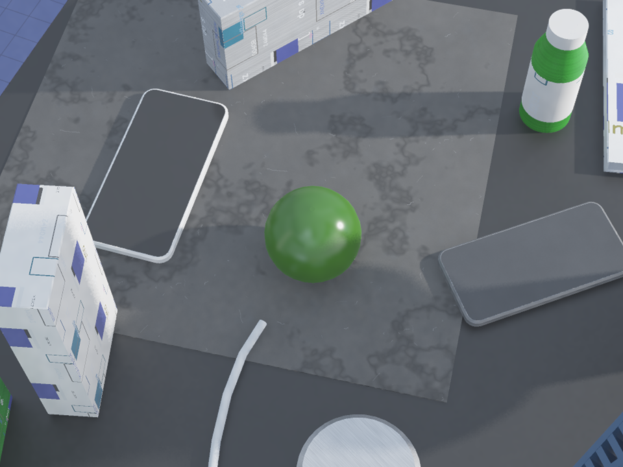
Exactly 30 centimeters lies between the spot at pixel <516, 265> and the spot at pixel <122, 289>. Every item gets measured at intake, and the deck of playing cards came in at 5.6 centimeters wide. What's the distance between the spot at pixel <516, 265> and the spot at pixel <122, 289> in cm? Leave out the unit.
30
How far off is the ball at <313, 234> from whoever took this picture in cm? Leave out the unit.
81.5
